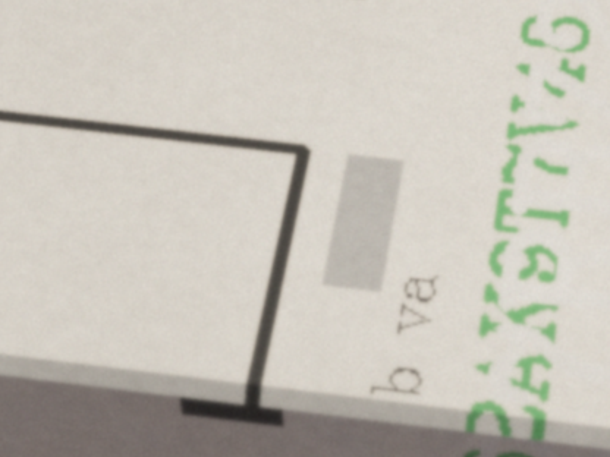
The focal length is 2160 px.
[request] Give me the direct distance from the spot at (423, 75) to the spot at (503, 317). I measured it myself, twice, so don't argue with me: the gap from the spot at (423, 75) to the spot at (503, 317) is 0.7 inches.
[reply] 0.7 inches
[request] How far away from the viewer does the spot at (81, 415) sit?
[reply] 4.7 inches
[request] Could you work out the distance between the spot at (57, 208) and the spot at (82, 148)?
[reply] 0.2 inches
